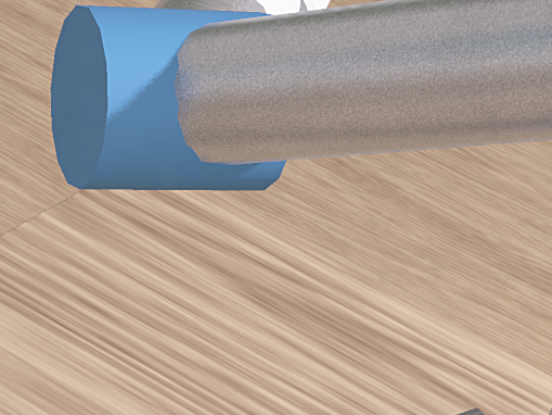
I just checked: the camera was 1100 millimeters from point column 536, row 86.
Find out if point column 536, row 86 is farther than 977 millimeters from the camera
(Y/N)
Y

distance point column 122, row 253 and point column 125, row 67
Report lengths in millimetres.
It comes to 483 millimeters.

